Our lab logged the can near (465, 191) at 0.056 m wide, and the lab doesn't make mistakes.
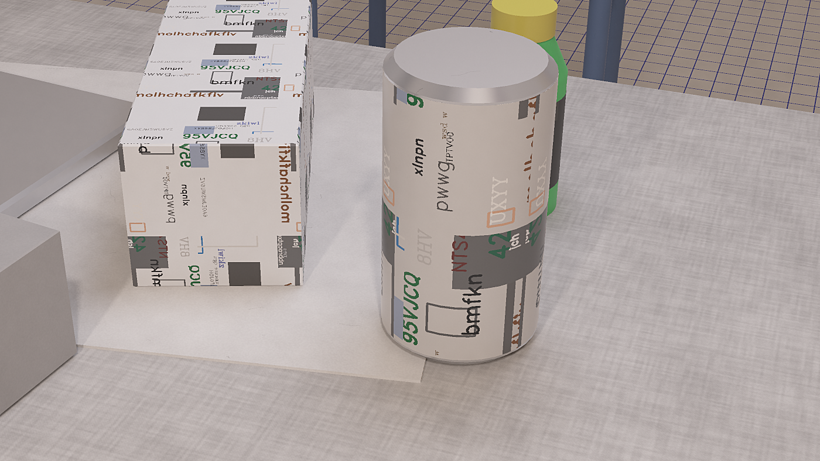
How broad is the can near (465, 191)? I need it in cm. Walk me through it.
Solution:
Physical size = 5.6 cm (given)
So the width is 5.6 cm.
